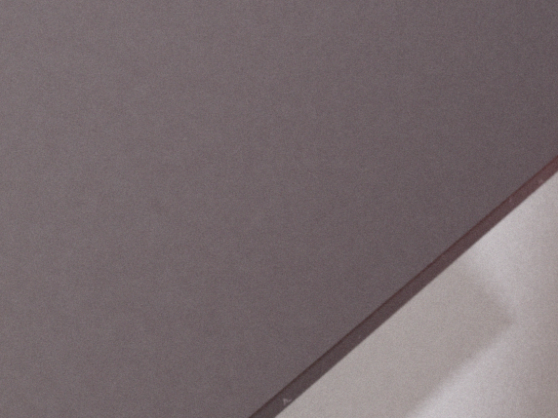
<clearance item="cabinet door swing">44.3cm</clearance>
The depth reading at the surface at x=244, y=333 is 32.8cm.
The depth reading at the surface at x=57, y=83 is 23cm.
